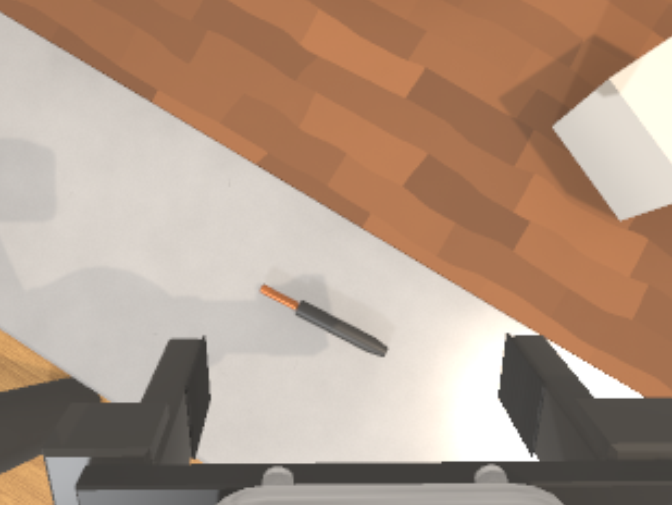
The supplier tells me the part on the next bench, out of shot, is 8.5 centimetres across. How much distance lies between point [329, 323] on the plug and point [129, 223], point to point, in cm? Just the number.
9.9
